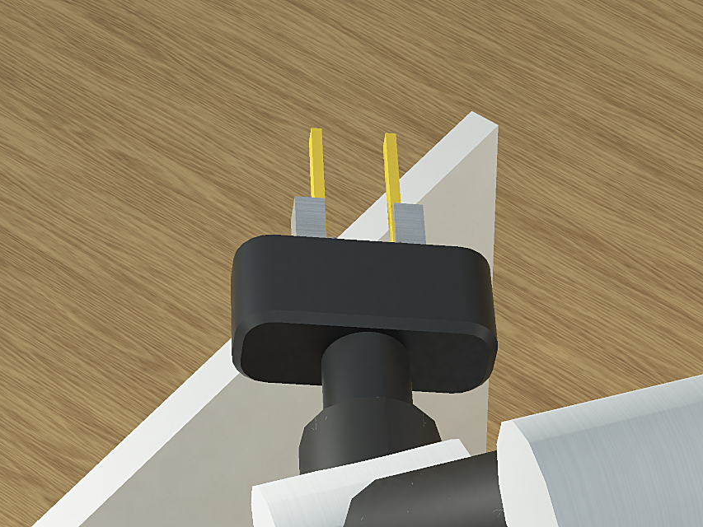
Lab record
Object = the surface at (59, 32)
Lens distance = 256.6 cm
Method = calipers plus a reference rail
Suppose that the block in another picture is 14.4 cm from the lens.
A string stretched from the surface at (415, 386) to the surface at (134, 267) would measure 114.6 cm.
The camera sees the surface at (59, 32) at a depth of 256.6 cm.
